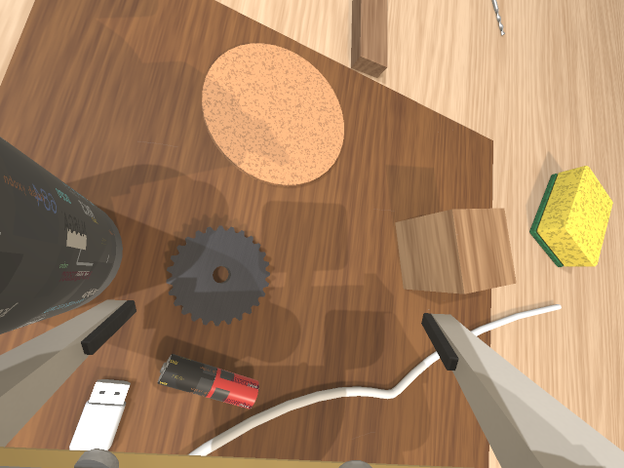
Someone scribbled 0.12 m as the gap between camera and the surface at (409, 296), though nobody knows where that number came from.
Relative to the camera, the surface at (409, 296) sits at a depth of 0.22 m.
